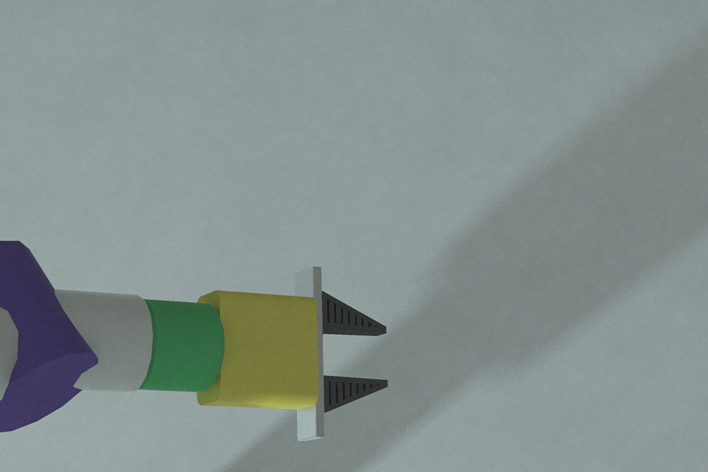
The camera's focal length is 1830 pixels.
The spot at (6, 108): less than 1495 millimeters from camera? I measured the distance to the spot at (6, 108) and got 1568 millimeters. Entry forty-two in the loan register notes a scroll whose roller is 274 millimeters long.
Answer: Nope.
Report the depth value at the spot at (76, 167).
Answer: 1546 millimeters.
